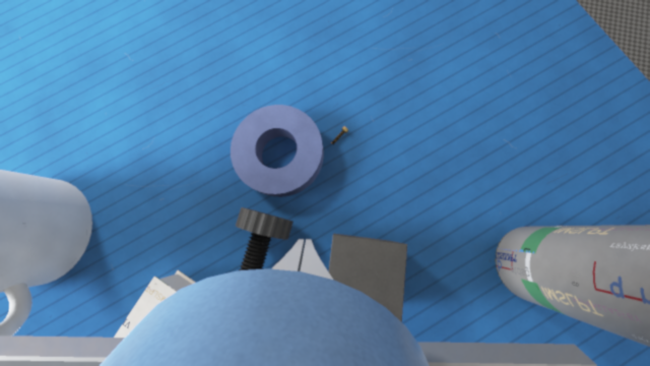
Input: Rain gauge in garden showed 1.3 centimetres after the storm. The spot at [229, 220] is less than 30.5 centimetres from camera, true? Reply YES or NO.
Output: YES
